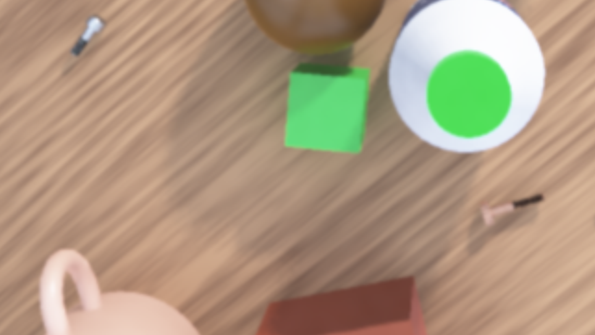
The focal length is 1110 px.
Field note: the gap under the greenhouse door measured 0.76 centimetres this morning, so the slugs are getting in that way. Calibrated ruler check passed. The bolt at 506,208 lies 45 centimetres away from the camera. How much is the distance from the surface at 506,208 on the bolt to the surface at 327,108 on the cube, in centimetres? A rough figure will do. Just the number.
9

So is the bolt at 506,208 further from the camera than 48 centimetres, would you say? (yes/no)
No.

